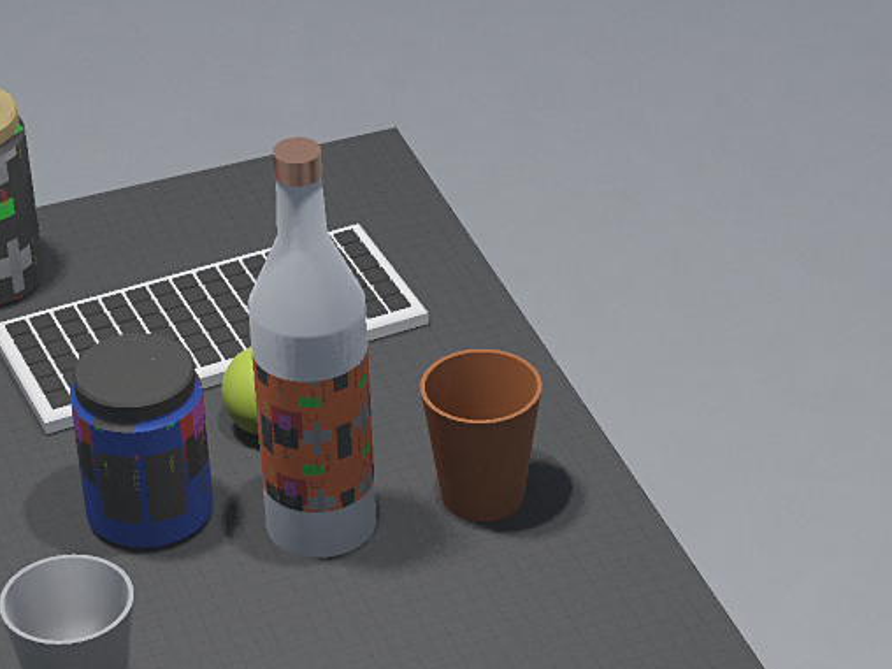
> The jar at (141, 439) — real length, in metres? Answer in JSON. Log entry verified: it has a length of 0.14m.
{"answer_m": 0.14}
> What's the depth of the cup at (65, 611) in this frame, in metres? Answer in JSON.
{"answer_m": 1.75}
